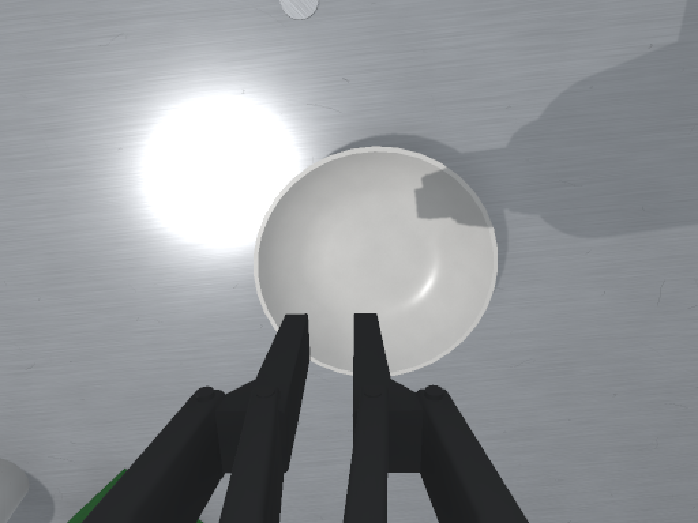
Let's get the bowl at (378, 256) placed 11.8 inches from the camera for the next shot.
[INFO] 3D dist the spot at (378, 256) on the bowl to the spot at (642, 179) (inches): 7.6
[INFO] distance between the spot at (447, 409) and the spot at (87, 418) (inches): 15
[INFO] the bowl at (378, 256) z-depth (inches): 12.9
